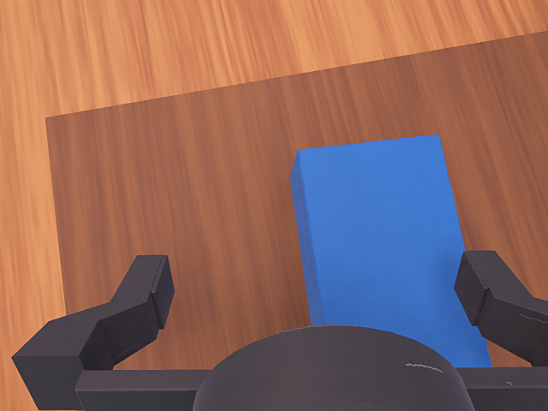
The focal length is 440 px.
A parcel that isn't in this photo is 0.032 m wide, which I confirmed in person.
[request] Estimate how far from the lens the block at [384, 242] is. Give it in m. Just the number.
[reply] 0.18
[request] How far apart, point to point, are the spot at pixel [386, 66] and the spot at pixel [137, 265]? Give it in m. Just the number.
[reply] 0.179
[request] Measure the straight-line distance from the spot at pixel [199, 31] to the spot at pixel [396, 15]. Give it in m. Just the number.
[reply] 0.115
